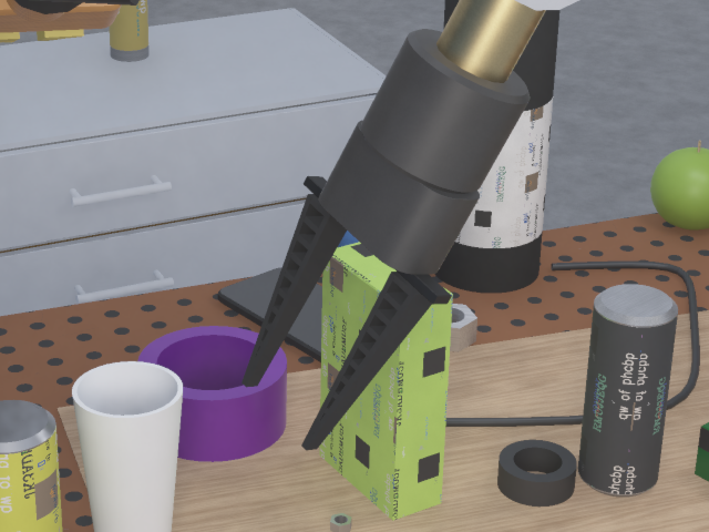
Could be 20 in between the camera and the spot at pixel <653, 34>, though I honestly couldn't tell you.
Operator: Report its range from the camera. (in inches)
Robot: ~173.6 in
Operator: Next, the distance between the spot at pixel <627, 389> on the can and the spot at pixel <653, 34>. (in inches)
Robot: ~133.4 in
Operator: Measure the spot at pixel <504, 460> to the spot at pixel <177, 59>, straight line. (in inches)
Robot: ~49.5 in
